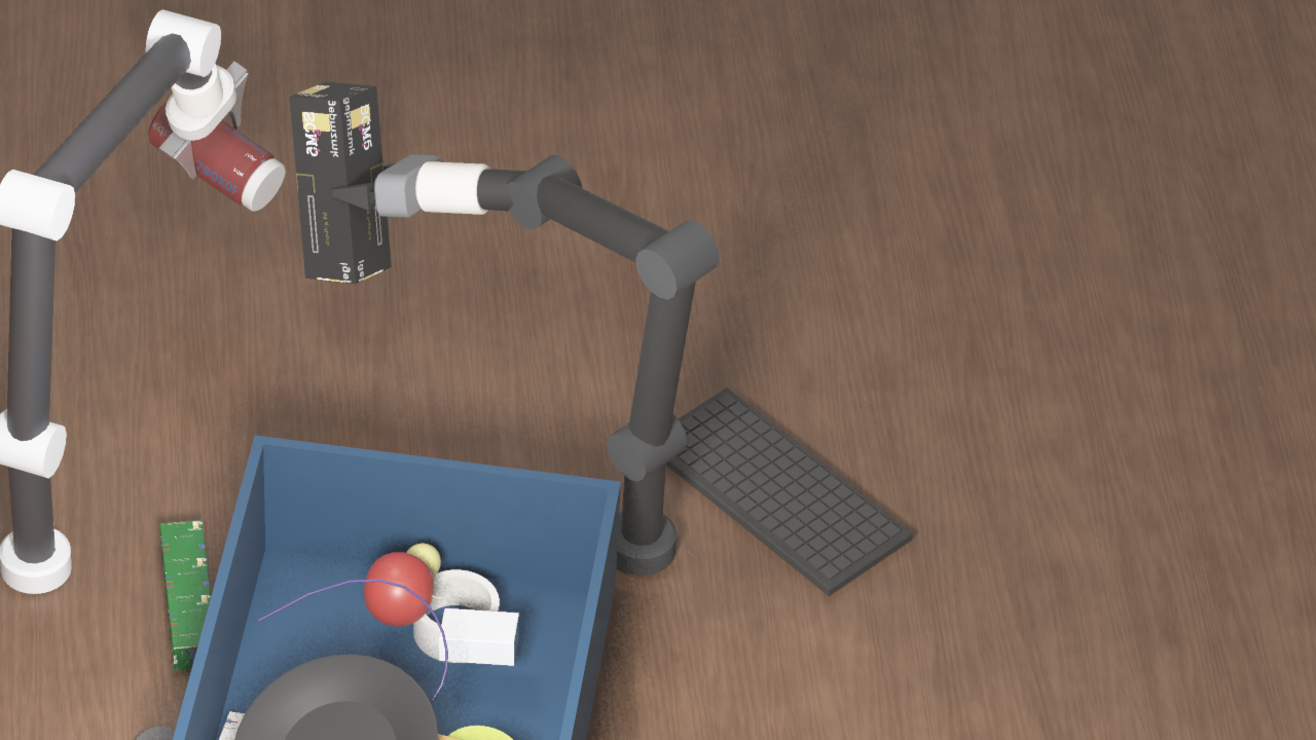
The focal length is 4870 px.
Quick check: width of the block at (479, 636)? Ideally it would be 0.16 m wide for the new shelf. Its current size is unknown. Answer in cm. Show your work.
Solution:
Depth ≈ 518.6 cm
Edge pixels: (446, 634), (517, 639)
Span in pixels = √((517 - 446)² + (639 - 634)²) = 71 px
Real span = depth × span in pixels / focal length = 518.6 × 71 / 4870 = 7.6 cm
